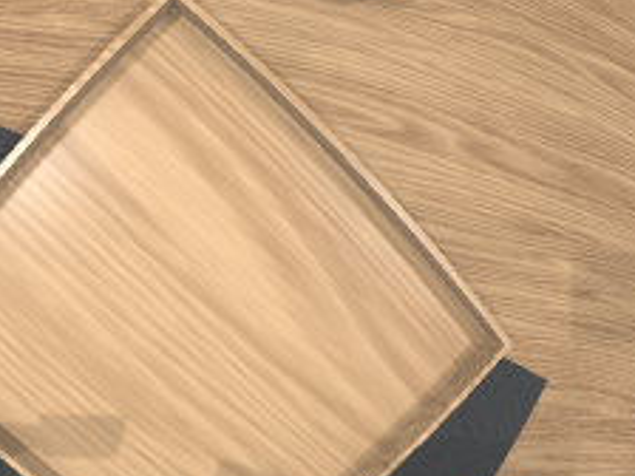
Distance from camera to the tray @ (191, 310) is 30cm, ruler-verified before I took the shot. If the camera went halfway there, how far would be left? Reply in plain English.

That comes to 15cm.

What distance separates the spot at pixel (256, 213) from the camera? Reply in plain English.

The depth is 30.4cm.

